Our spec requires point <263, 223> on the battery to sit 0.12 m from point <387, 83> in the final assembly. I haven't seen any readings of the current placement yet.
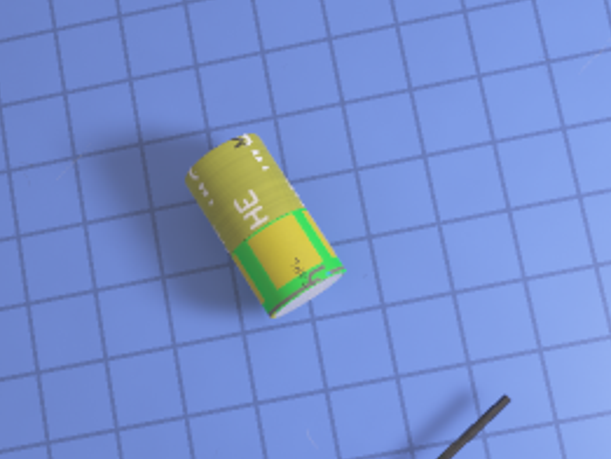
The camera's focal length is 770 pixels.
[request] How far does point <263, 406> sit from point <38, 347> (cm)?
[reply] Close to 9.2 cm.
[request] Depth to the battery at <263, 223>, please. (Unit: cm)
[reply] Maybe 27.2 cm.
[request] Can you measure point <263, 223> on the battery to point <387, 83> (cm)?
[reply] They're about 8.4 cm apart.
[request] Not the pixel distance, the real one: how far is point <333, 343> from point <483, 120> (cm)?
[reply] I get 10.5 cm.
